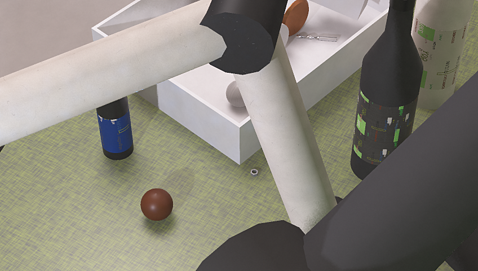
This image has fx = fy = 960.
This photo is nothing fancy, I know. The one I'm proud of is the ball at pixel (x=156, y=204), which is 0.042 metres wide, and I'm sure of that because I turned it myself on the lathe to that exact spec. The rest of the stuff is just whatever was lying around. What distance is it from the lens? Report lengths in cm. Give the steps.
Physical size = 4.2 cm, as given
Edge pixels: (140, 204), (172, 204)
Apparent size = 172 - 140 = 32 px
Distance from the camera = focal length × physical size / apparent size = 960 × 4.2 / 32 = 126.0 cm
